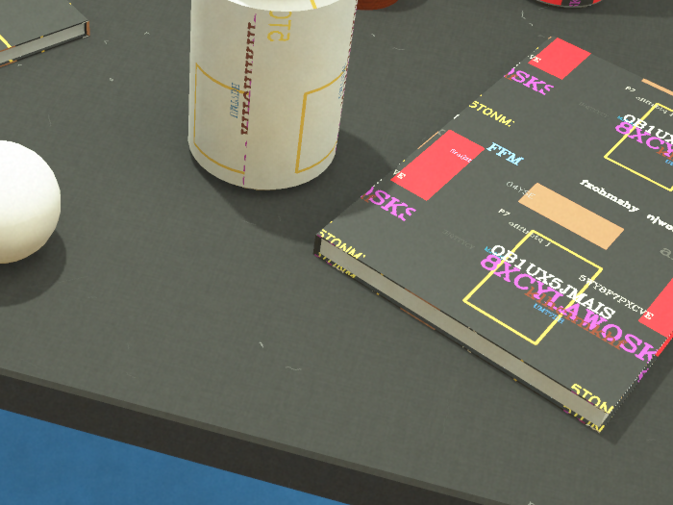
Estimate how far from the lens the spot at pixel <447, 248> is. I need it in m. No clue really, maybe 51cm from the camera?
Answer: It's roughly 0.541 m from the lens.
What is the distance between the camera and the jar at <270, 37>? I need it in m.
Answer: I'd estimate 0.503 m.
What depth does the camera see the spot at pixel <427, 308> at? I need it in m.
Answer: The spot at pixel <427, 308> sits about 0.522 m away.
